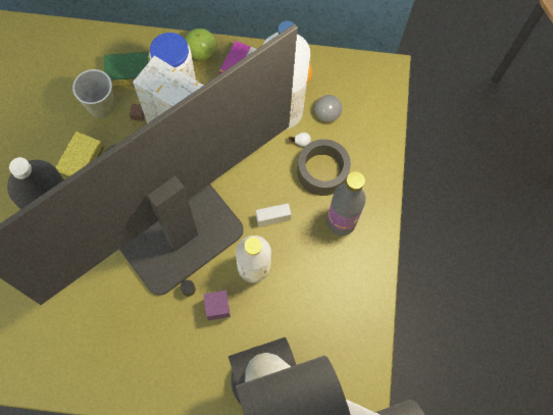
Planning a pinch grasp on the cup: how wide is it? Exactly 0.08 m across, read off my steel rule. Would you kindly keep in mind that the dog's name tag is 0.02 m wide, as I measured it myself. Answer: 0.08 m
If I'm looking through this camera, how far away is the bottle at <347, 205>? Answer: 1.08 m
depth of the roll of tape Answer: 1.24 m
